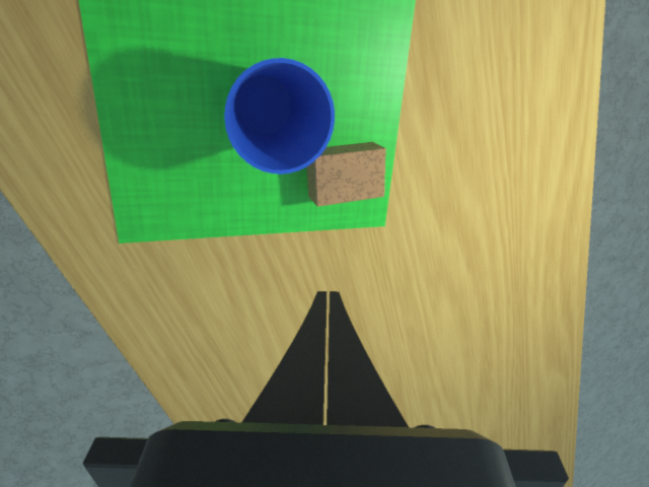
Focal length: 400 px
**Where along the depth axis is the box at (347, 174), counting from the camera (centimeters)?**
Depth: 39 cm.

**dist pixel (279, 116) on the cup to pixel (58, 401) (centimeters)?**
I get 154 cm.

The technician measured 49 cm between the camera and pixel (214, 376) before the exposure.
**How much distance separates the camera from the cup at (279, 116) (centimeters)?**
The camera is 38 cm from the cup at (279, 116).

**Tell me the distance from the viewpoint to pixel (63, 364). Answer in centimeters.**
139 cm.

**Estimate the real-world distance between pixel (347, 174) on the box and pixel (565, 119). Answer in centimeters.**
It comes to 30 cm.

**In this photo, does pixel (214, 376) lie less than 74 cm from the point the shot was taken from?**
yep

